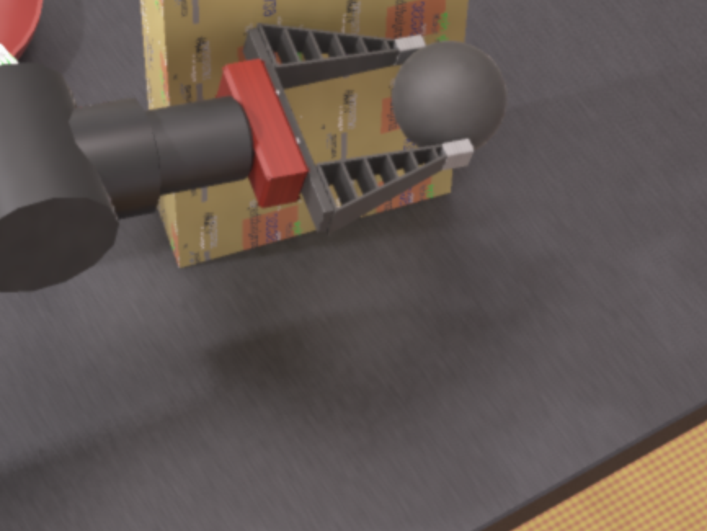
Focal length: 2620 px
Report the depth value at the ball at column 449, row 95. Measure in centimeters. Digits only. 148
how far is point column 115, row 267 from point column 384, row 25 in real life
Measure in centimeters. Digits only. 27
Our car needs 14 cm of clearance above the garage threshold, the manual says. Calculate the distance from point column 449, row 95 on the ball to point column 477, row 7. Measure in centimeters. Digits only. 35
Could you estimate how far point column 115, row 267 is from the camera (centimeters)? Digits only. 170
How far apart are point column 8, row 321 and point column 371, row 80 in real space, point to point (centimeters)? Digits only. 29
